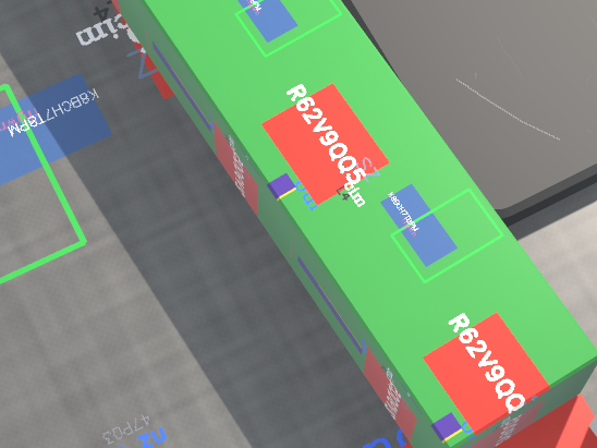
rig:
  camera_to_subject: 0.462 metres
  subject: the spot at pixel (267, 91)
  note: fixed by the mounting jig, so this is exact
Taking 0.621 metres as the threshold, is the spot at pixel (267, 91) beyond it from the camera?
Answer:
Nope.
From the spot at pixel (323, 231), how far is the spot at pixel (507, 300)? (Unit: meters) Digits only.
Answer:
0.052
